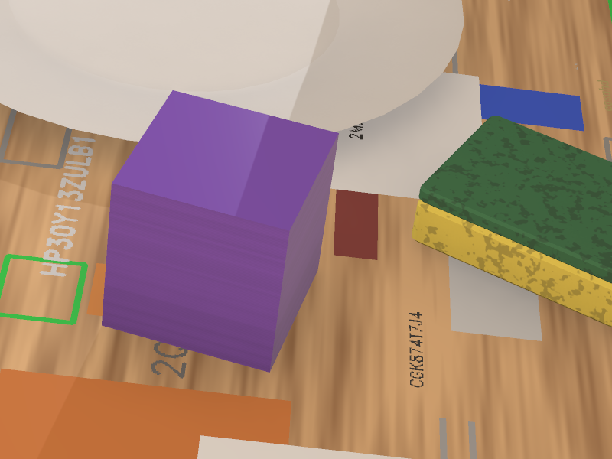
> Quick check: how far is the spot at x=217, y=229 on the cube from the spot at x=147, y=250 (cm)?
About 2.8cm
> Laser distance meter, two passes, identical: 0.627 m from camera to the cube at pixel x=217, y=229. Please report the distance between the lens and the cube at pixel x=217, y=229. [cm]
62.7cm
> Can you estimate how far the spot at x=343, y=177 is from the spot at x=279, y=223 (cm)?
About 13.2cm
